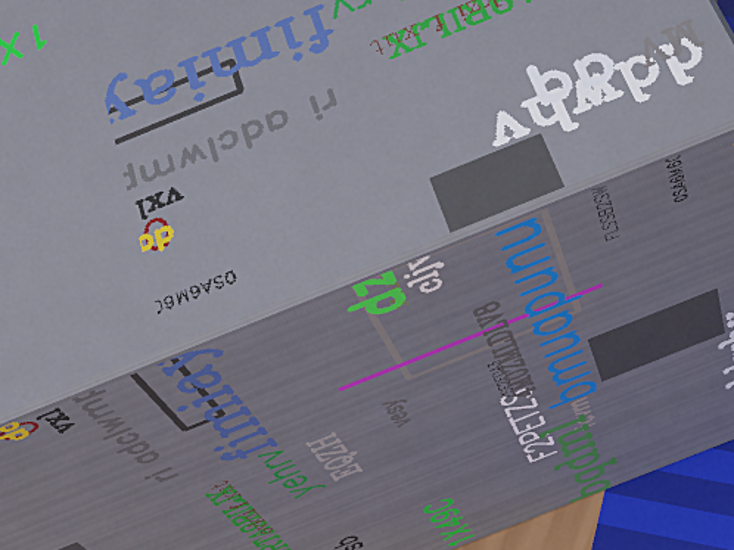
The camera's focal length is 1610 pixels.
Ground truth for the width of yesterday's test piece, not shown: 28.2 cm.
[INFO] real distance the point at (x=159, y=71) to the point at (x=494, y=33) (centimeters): 4.4
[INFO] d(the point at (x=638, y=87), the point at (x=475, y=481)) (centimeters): 7.8
